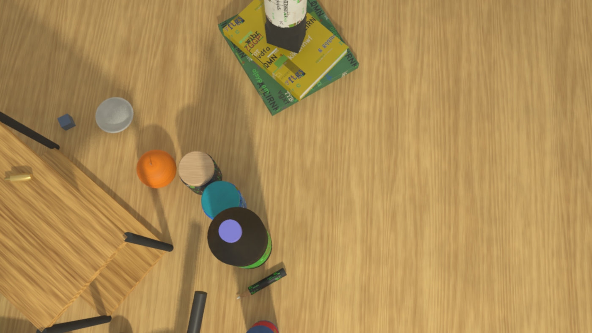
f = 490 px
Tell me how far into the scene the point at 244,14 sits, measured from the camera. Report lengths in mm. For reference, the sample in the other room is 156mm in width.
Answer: Depth: 1028mm.
